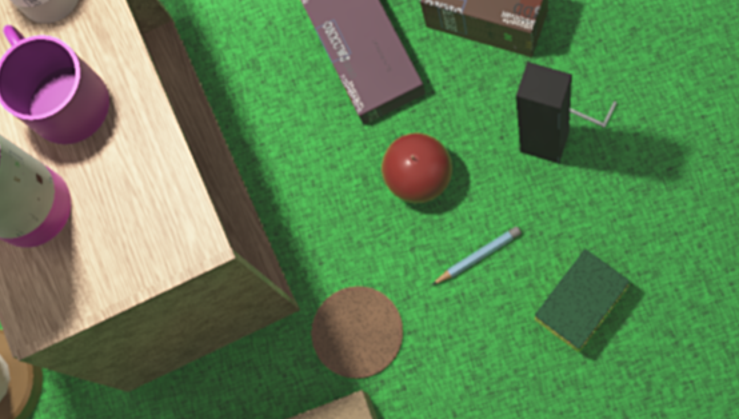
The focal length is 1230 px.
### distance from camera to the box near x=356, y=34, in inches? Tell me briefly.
The camera sees the box near x=356, y=34 at a depth of 55 inches.

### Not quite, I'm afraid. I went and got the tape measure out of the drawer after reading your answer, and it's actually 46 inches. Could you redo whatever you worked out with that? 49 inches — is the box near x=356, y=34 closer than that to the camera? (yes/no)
yes

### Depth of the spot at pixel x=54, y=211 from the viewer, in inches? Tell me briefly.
In camera coordinates, the spot at pixel x=54, y=211 has a depth of 36 inches.

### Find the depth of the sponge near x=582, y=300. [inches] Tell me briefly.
The sponge near x=582, y=300 has a depth from the camera of 43 inches.

